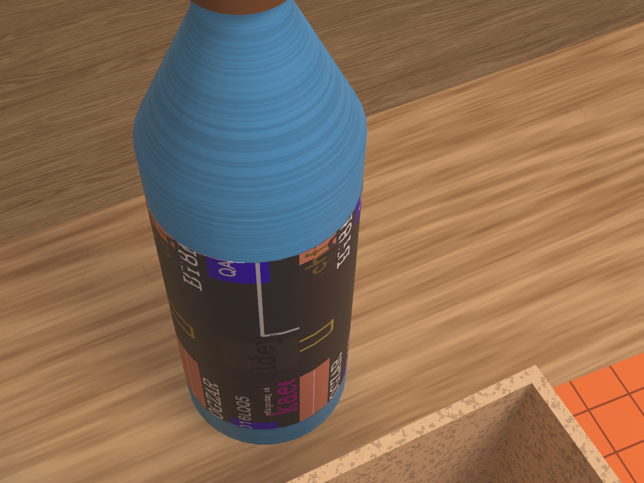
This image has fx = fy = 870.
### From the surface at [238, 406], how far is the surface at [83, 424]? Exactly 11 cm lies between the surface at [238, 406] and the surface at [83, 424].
11 cm

